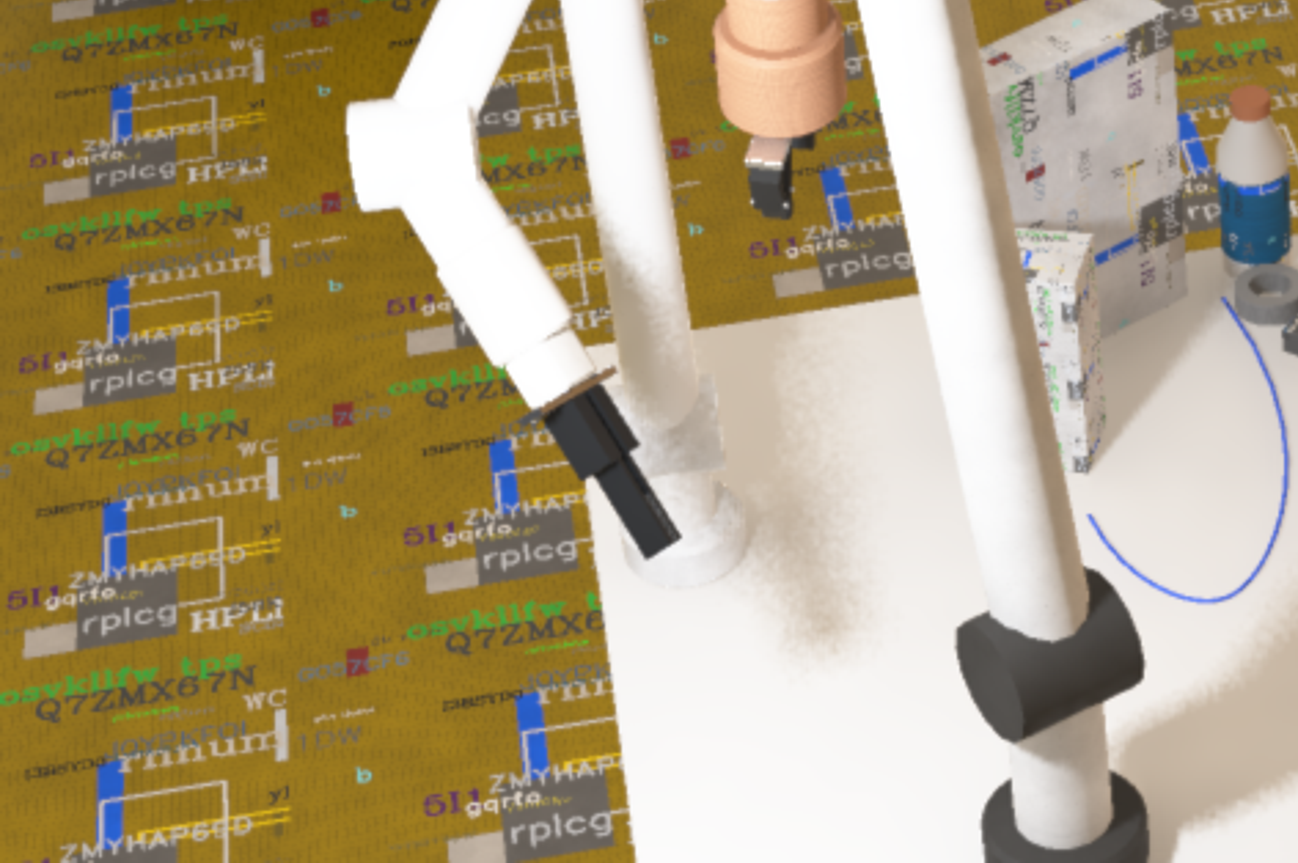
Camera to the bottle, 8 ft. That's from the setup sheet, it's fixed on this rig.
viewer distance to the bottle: 8 ft
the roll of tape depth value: 8 ft
